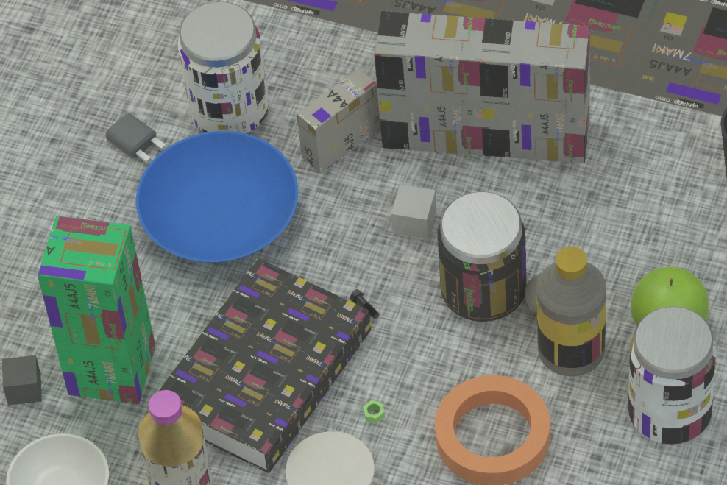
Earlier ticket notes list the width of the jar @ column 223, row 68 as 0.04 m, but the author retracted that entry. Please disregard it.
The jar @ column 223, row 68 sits 3.02 m from the camera.
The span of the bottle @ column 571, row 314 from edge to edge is 0.07 m.
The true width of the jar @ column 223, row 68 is 0.08 m.
